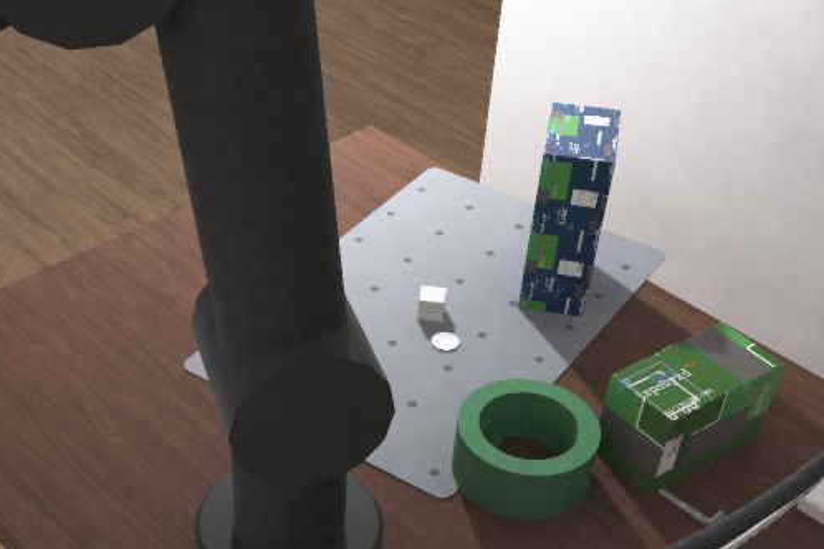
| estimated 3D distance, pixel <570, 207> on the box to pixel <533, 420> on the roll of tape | 0.2 m |
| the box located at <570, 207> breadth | 0.06 m |
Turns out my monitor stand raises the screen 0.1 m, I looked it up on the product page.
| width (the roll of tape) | 0.1 m |
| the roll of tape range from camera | 0.95 m |
